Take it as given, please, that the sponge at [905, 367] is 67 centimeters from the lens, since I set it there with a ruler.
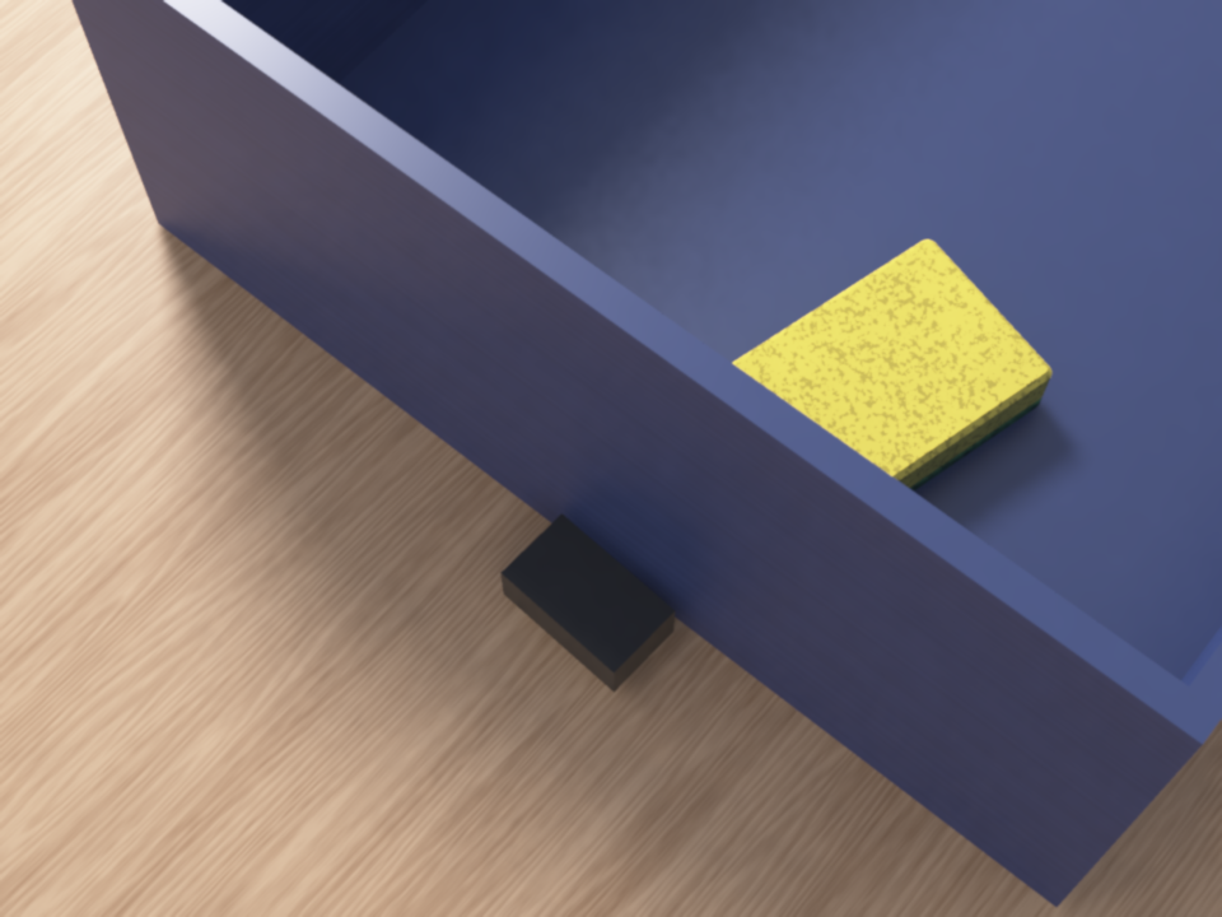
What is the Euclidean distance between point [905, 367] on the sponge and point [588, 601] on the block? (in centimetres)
13.7
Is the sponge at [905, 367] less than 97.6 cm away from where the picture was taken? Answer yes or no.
Yes
